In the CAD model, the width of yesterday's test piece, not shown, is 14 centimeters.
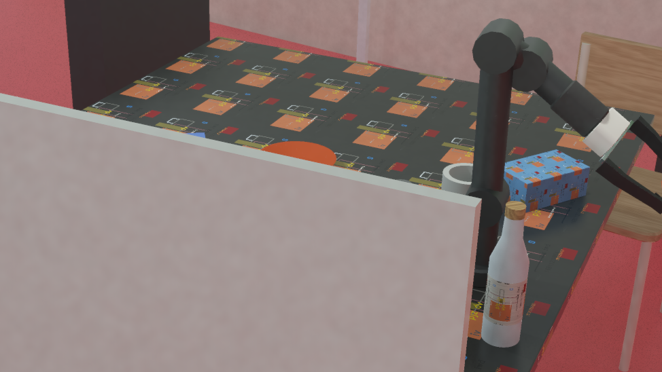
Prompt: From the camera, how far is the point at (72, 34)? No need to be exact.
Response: 331 centimeters

